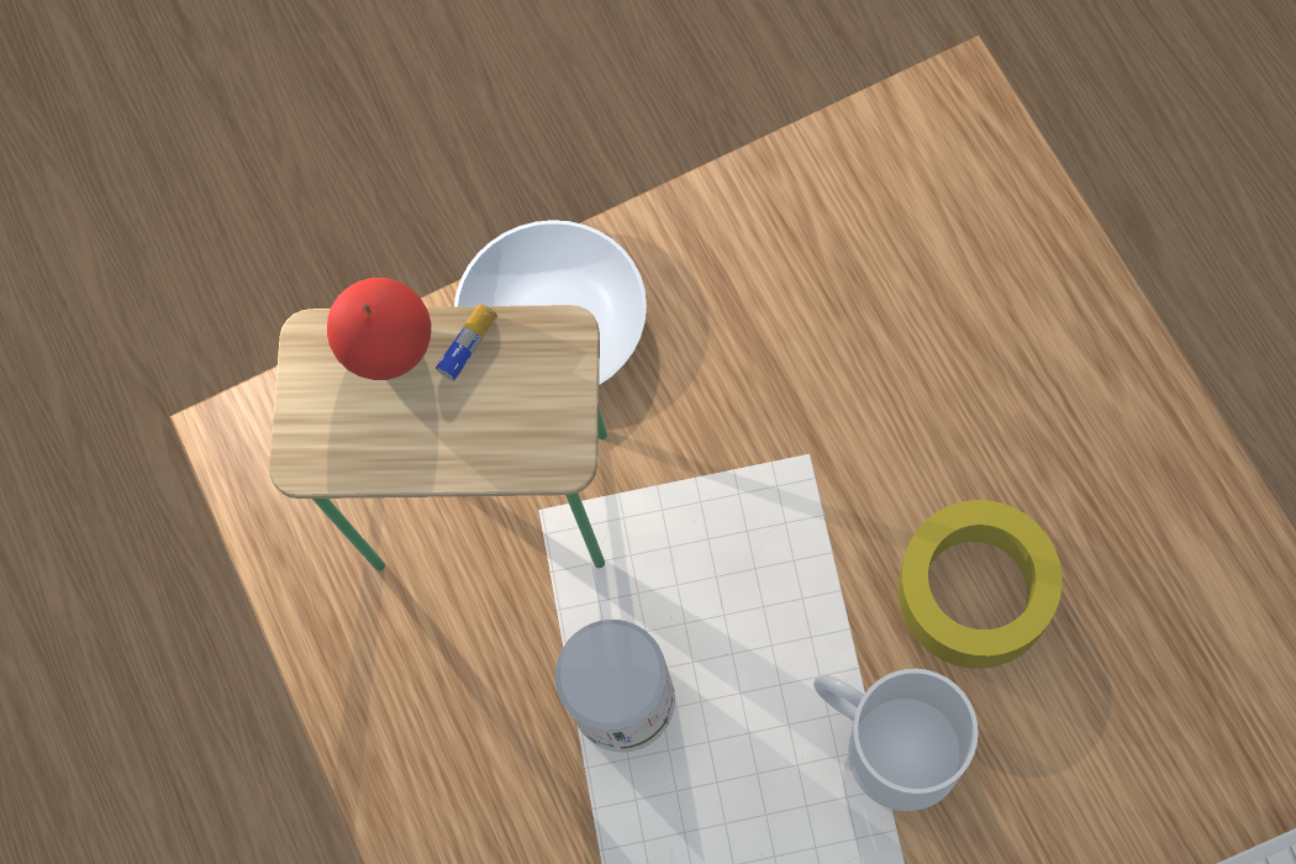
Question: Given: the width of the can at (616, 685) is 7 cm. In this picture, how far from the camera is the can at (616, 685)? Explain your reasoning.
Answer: True span = 7.0 cm (your figure)
Edges: (571, 715), (662, 655)
Span in pixels = sqrt((662 - 571)**2 + (715 - 655)**2) = 109 px
Focal length ~ 1800 px
Depth = focal length * true span / span in pixels = 1800 * 7.0 / 109 = 115.6 cm
